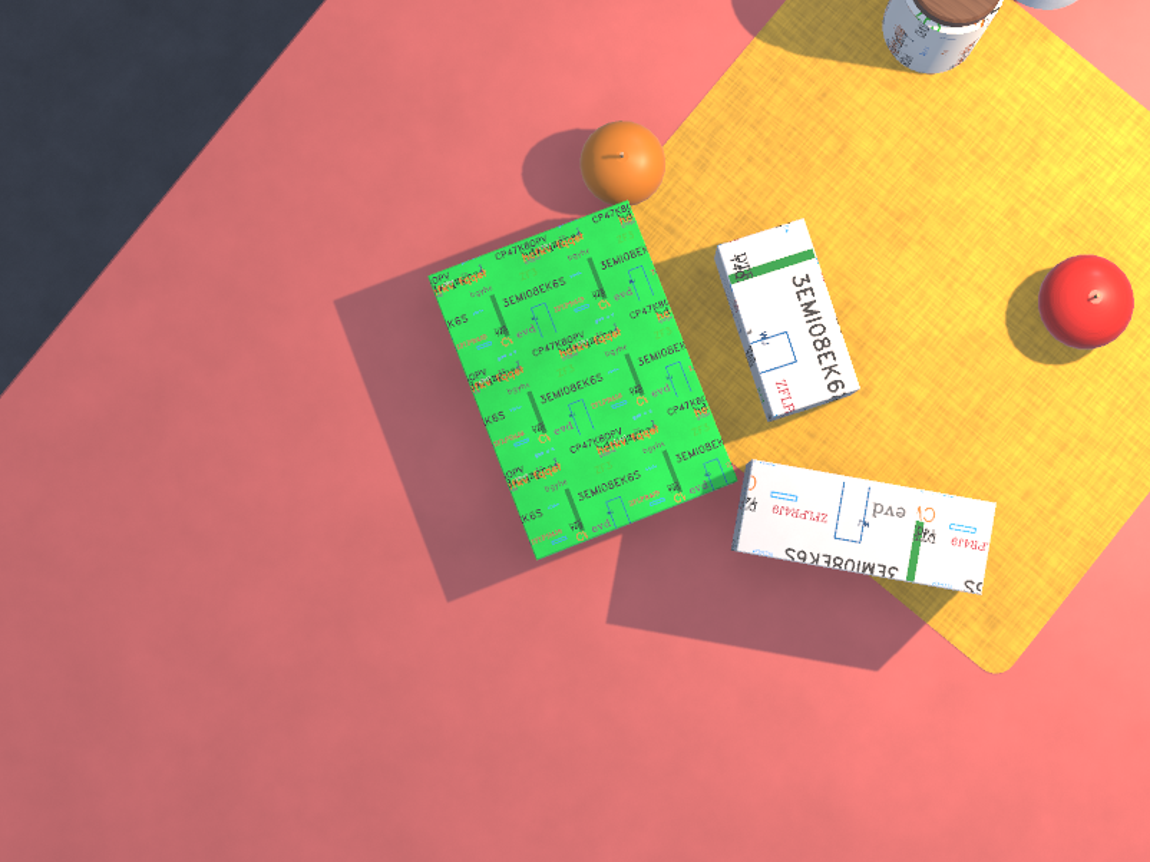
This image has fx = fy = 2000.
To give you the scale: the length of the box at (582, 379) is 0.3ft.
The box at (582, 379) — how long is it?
0.3ft.
